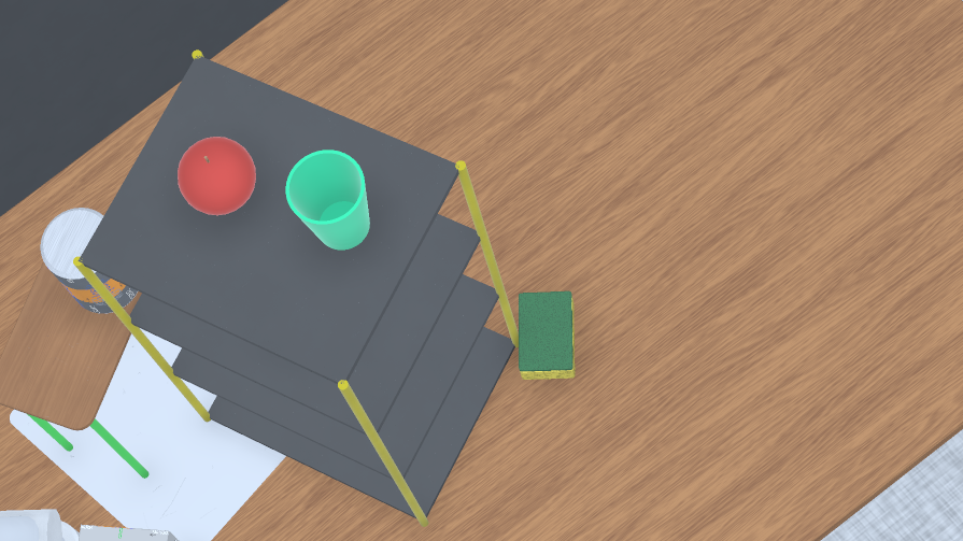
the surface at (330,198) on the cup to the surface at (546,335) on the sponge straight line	49 centimeters
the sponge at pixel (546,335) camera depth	229 centimeters
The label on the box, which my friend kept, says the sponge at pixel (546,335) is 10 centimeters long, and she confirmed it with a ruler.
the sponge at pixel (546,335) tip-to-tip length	10 centimeters
